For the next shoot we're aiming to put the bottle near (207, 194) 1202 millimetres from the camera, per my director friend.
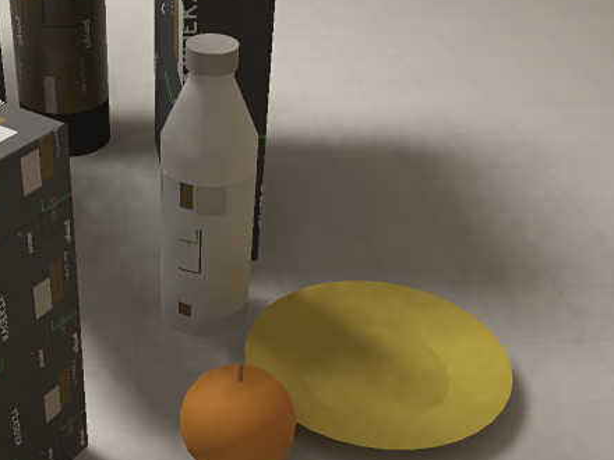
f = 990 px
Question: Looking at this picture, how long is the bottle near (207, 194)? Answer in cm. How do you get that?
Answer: Depth ≈ 60.0 cm
Edge pixels: (209, 34), (209, 335)
Span in the image = 335 − 34 = 301 px
Actual span = depth × span in the image / focal length = 60.0 × 301 / 990 = 18.2 cm
